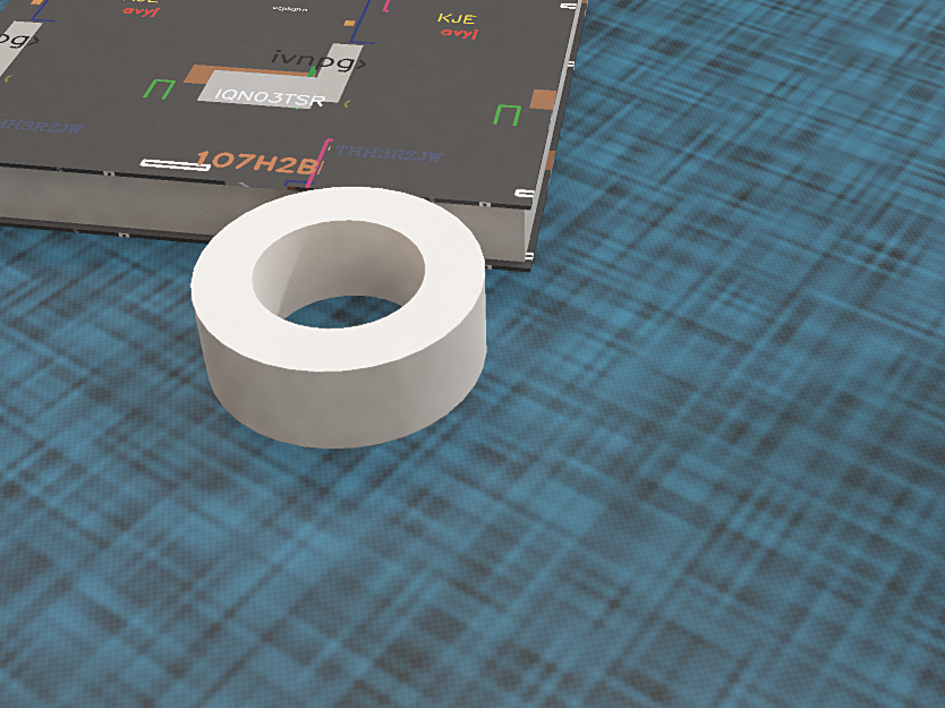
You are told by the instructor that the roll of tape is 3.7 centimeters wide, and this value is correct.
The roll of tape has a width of 3.7 centimeters.
